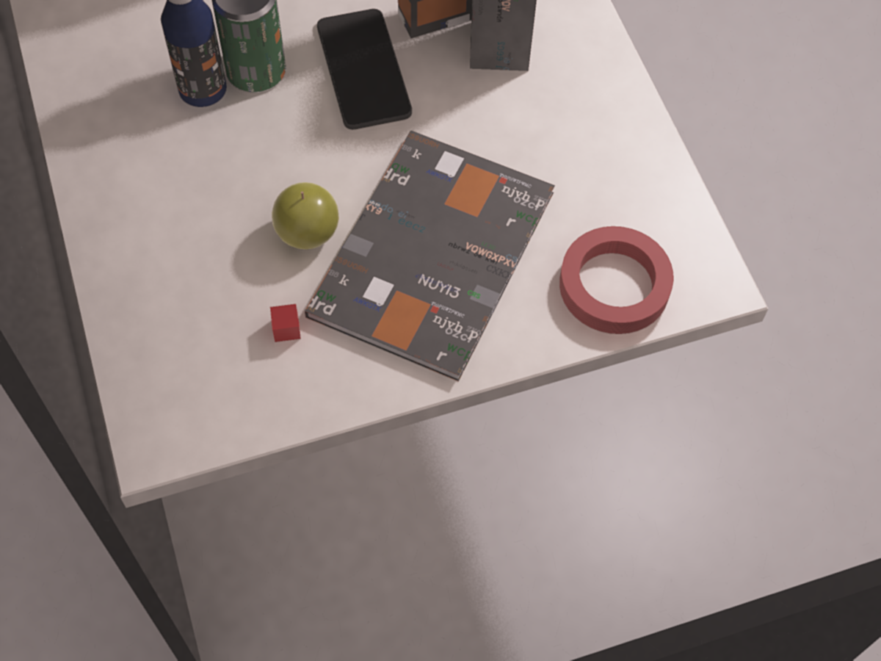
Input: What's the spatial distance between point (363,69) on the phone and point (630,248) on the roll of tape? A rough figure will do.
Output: Looks like 0.4 m.
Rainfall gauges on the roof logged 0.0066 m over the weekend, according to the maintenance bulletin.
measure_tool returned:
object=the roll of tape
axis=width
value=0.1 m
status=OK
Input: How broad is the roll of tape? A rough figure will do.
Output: 0.1 m wide.
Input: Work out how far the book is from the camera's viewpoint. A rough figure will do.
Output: Depth: 1.2 m.
